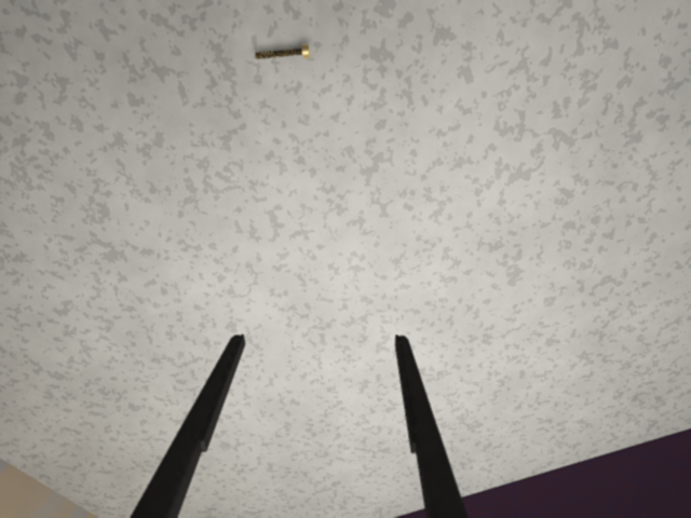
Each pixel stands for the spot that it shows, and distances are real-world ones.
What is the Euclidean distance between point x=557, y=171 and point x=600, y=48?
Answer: approx. 93 mm
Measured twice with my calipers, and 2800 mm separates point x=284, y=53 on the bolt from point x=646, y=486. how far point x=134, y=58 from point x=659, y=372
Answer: approx. 627 mm
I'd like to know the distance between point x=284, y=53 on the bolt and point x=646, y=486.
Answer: 2800 mm
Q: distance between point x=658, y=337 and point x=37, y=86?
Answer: approx. 637 mm
